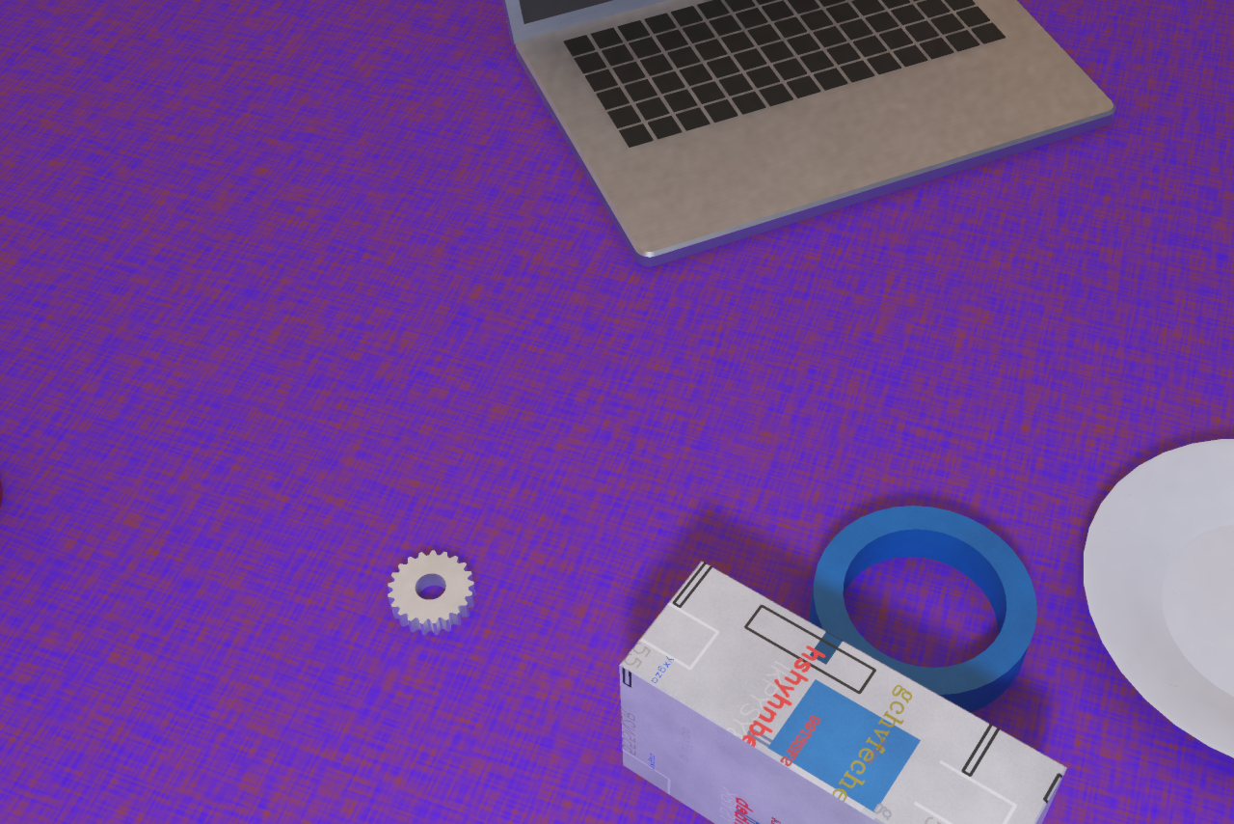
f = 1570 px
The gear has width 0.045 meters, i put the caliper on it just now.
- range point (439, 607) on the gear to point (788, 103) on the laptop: 0.449 meters.
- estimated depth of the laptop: 1.067 meters.
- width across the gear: 0.045 meters.
